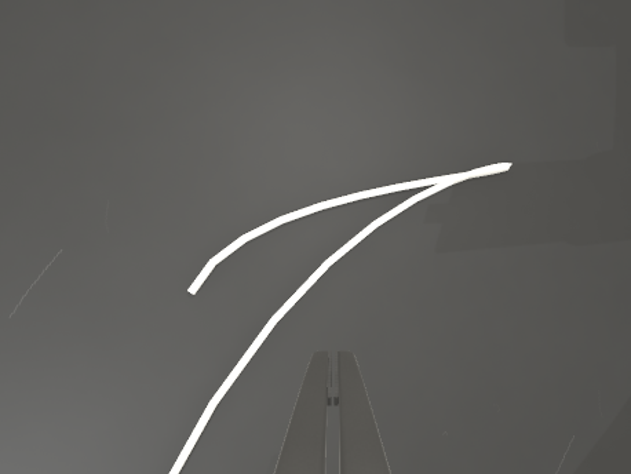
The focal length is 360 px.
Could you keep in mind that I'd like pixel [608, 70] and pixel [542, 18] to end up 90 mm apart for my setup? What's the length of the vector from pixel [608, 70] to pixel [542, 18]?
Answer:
70 mm
